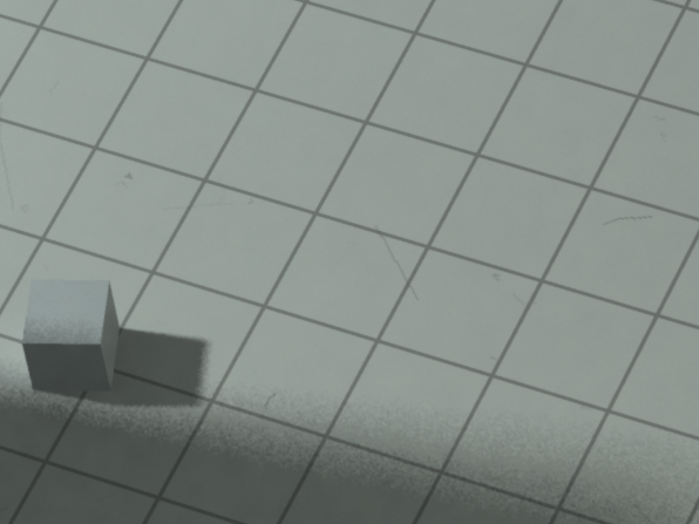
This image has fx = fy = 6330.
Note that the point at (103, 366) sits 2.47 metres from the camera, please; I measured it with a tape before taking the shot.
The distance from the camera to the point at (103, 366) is 2.47 metres.
